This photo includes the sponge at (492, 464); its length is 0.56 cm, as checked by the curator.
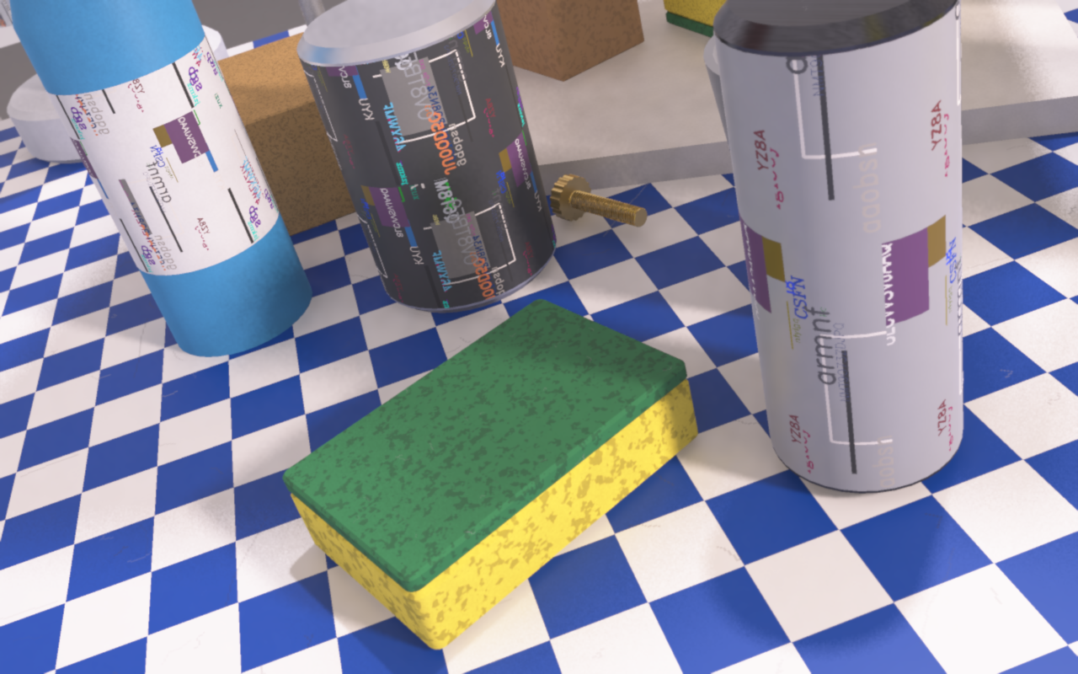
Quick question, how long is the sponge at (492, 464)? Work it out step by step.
0.56 cm can't be right, so I'll go by the picture.
Distance from the camera ≈ 31.3 cm
Edges: (348, 573), (630, 337)
Span in the image = √((630 − 348)² + (573 − 337)²) = 368 px
Focal length ≈ 1070 px
Physical span = distance from the camera × span in the image / focal length = 31.3 × 368 / 1070 = 10.8 cm
